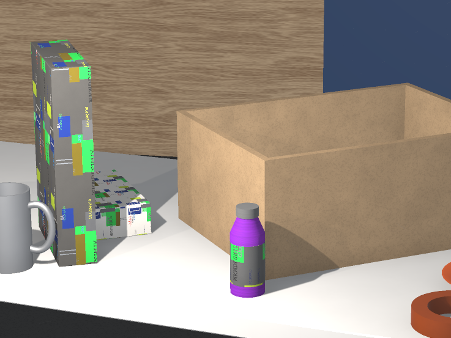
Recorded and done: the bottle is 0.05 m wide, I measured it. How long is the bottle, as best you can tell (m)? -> 0.14
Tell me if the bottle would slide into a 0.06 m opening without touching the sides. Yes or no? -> Yes
